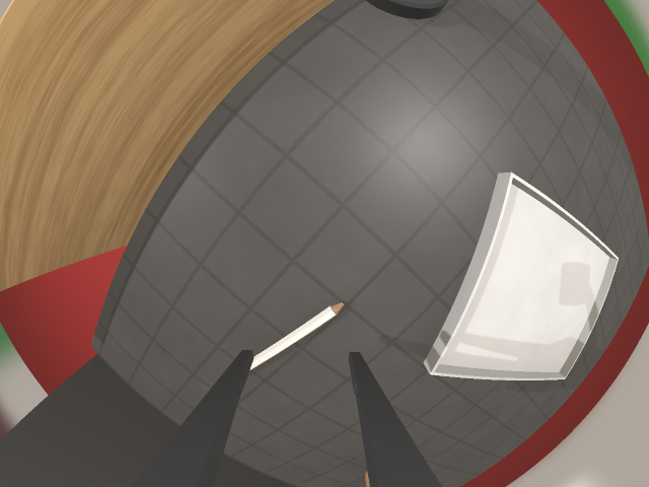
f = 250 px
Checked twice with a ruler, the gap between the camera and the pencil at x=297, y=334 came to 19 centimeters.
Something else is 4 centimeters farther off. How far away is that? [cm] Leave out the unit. 23
